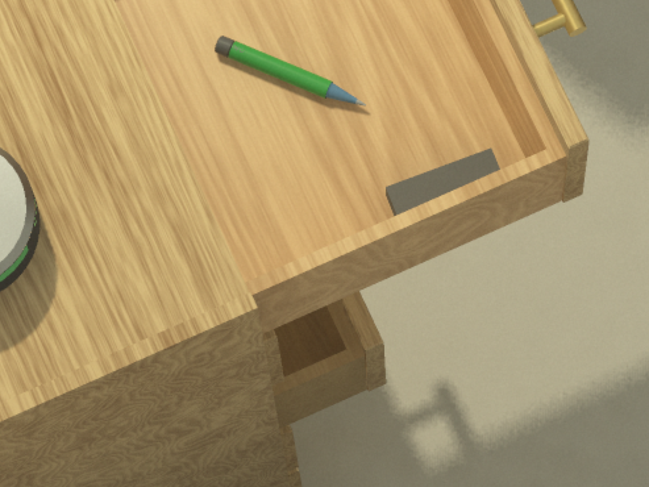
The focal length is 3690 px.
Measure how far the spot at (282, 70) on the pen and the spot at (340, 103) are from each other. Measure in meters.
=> 0.04
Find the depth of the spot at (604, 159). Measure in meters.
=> 2.56
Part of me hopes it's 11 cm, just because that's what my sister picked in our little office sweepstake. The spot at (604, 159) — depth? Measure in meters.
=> 2.56
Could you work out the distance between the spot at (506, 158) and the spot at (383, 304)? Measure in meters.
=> 0.47
